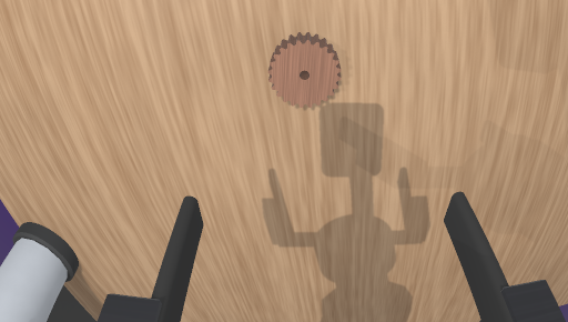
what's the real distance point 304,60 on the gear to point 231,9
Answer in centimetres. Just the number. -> 5.5
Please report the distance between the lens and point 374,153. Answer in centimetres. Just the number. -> 25.1
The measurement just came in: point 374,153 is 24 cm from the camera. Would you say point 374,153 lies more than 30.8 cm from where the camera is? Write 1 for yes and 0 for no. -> 0
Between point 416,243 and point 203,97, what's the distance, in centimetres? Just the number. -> 21.6
